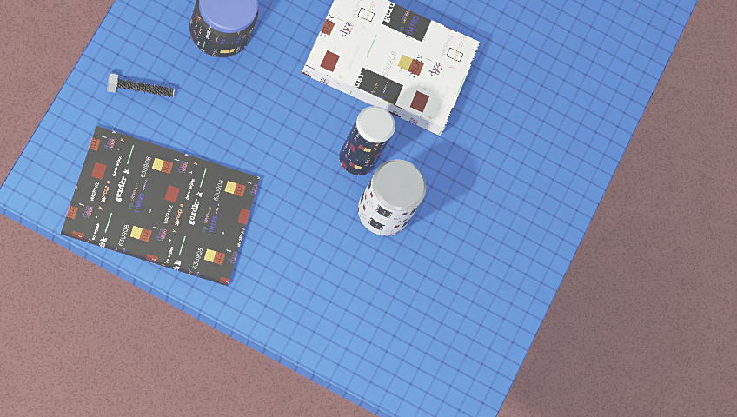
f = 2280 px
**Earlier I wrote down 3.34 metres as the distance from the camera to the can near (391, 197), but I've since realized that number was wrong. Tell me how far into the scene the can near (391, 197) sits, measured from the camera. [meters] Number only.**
3.06

